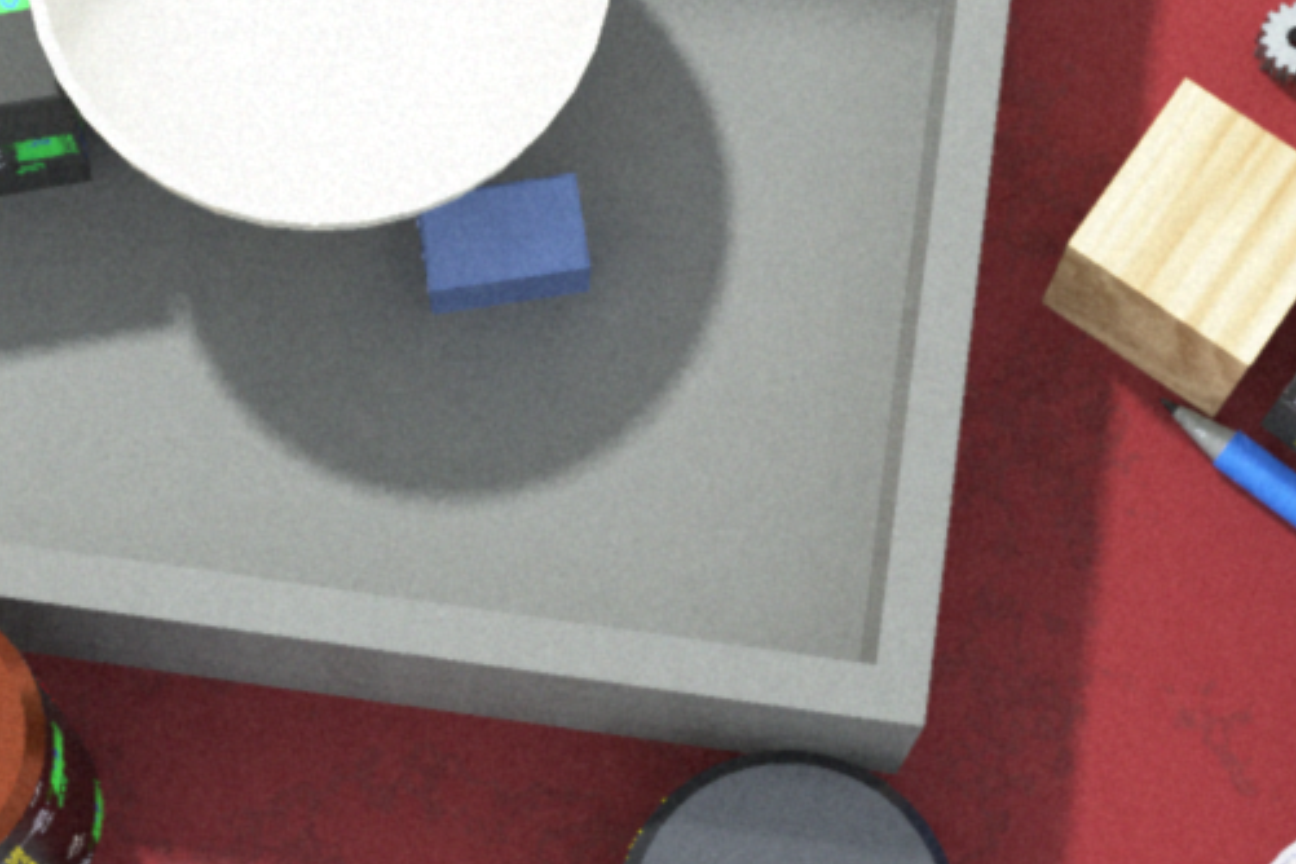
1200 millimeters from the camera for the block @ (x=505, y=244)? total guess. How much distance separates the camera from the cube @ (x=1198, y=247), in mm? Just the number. 964
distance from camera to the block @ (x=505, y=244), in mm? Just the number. 988
